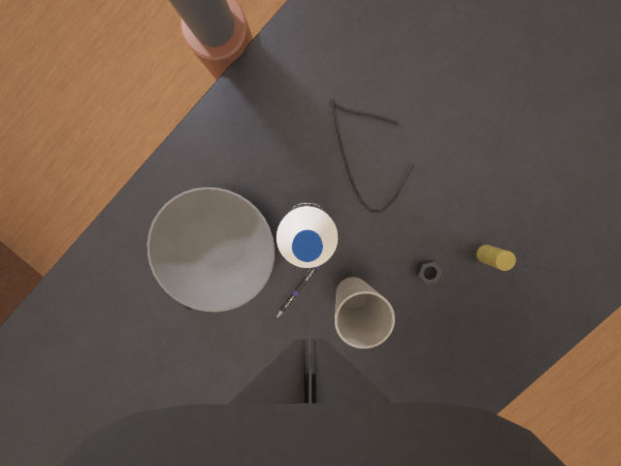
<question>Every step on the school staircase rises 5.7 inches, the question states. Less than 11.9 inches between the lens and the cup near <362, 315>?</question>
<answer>no</answer>
